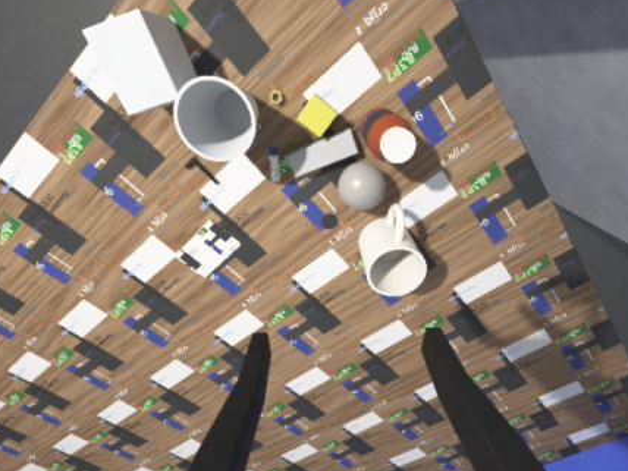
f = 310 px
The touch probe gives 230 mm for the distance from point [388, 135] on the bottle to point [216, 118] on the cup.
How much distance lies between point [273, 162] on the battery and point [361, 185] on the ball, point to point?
128 mm
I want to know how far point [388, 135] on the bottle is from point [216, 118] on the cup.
230 mm
